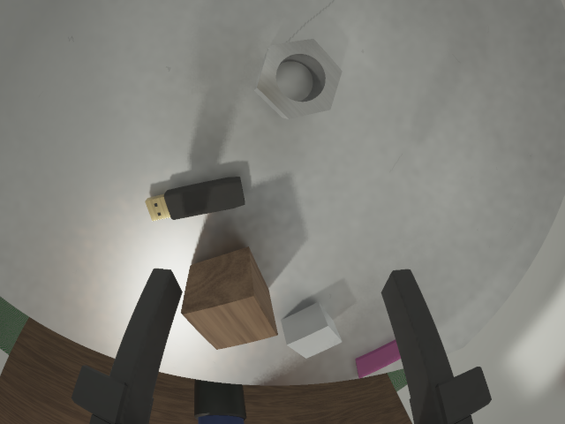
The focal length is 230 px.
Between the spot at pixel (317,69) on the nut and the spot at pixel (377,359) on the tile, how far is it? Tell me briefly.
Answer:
approx 33.9 cm
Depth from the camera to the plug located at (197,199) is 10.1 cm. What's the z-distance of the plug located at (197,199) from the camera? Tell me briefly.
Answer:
According to the information above, 10.1 cm.
